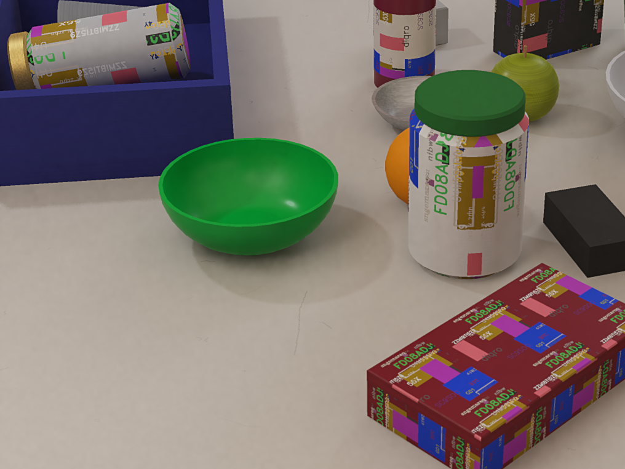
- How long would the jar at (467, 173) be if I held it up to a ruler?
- 14.3 cm
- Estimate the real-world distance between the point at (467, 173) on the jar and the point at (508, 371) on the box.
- 15.7 cm
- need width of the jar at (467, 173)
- 7.9 cm
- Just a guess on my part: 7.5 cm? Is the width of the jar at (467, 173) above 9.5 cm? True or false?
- false
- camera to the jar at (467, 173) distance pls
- 93.2 cm
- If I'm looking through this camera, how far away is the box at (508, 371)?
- 83.5 cm
